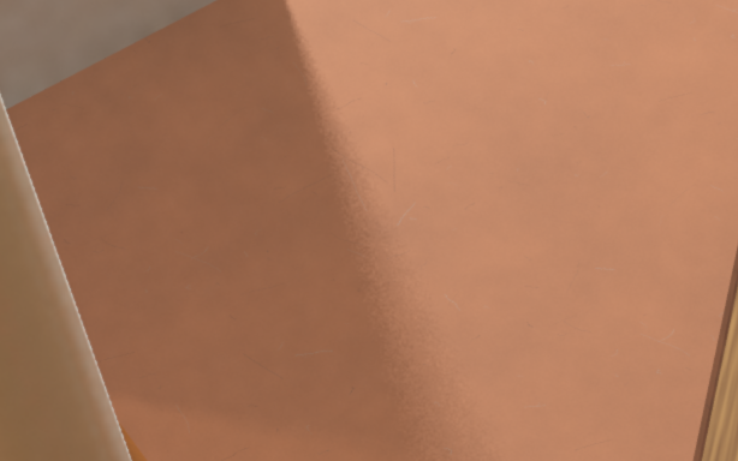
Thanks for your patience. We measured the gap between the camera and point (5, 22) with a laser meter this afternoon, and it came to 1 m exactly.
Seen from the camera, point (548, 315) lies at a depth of 1 m.
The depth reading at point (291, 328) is 1 m.
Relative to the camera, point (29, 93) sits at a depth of 1 m.
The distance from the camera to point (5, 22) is 1 m.
